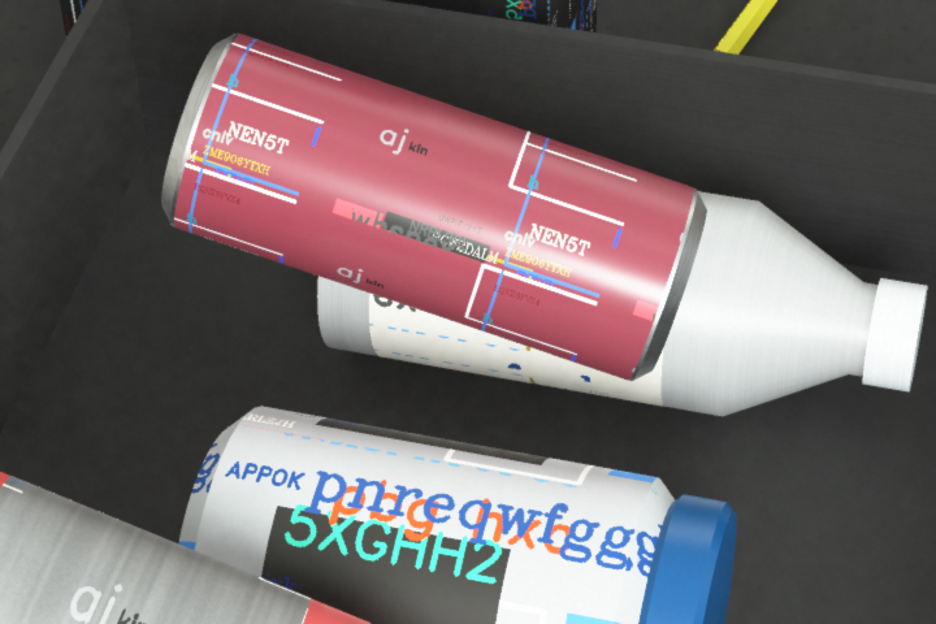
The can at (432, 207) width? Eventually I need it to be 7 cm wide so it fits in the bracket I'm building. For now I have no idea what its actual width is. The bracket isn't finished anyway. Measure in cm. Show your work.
Distance from the camera ≈ 67.0 cm
Endpoints: (399, 302), (464, 111)
Apparent size = √((464 - 399)² + (302 - 111)²) = 202 px
Focal length ≈ 2610 px
Real size = distance from the camera · apparent size / focal length = 67.0 · 202 / 2610 = 5.2 cm
